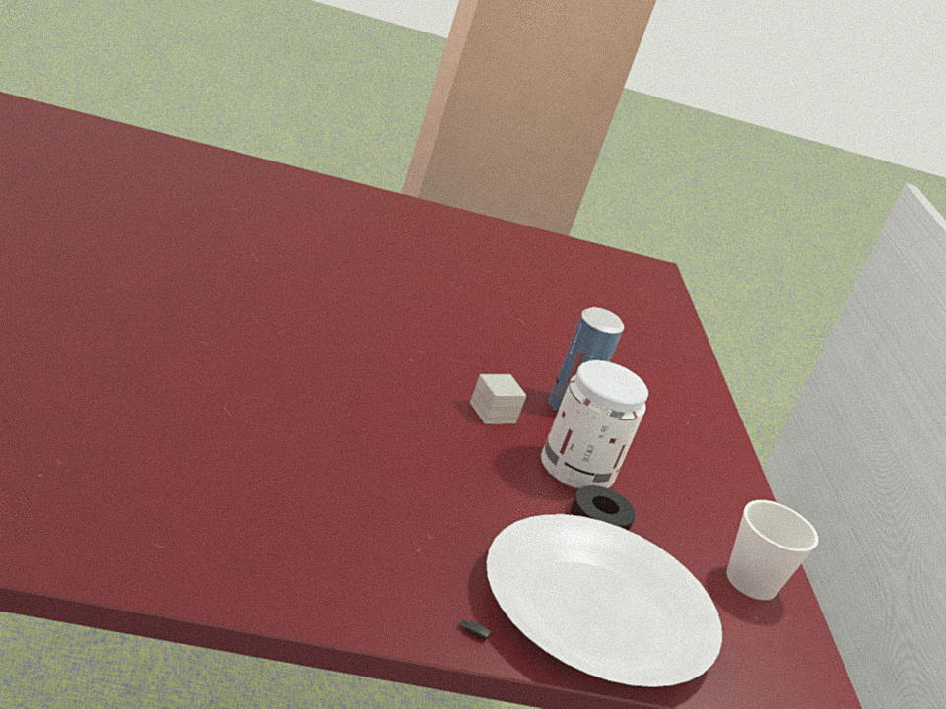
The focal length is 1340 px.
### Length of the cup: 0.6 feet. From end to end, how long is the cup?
0.6 feet

